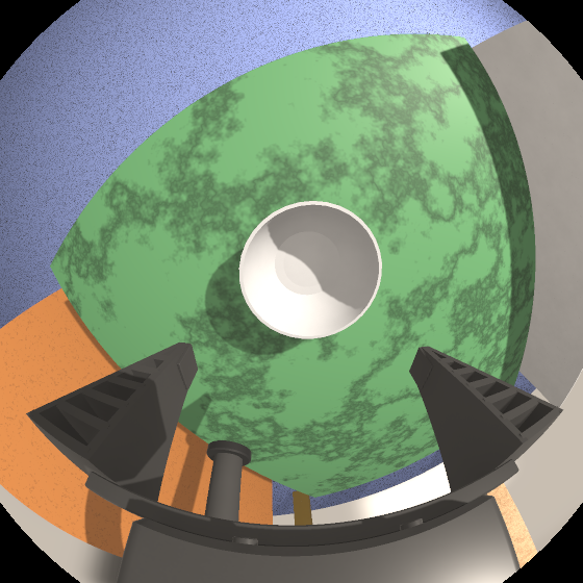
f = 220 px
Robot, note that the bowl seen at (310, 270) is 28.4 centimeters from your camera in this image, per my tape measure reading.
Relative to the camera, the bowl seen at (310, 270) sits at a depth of 28.4 centimeters.
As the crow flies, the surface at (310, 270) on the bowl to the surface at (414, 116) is 27.2 centimeters.
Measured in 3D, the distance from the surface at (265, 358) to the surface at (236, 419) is 18.3 centimeters.
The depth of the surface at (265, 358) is 34 centimeters.
